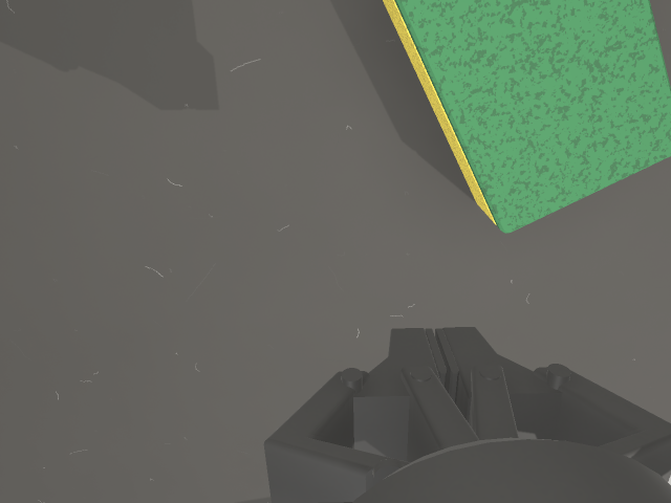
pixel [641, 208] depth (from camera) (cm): 18
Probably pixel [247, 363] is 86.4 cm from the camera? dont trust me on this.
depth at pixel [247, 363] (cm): 22.7
